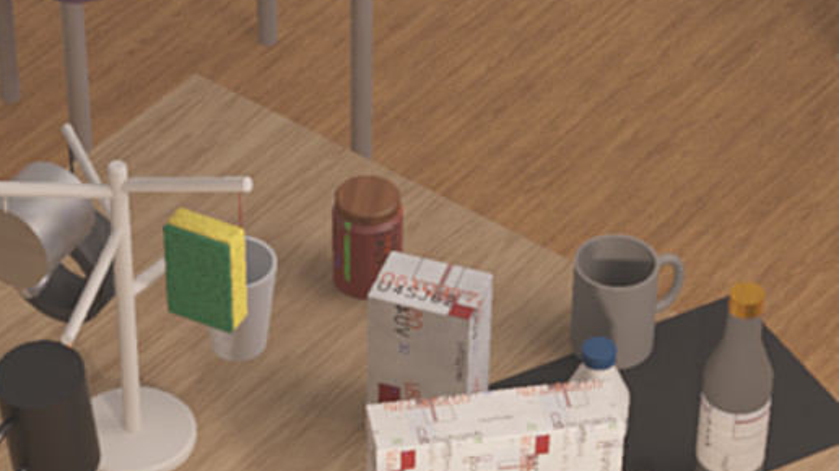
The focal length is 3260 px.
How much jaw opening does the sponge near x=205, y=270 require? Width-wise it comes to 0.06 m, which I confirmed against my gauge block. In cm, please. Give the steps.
Real size = 6.0 cm (your figure)
There's nothing to calculate: the width is 6.0 cm.
